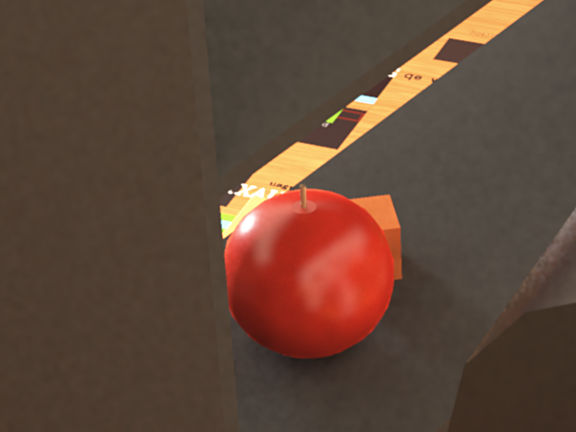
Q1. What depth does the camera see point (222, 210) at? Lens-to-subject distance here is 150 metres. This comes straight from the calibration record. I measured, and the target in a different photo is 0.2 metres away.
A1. I think there's been a mix-up: it looks like 3.057 metres, not 150 metres.

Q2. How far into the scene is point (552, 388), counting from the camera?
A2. Around 0.447 metres.

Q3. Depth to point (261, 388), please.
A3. Around 0.927 metres.

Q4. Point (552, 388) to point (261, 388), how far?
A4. Around 0.485 metres.

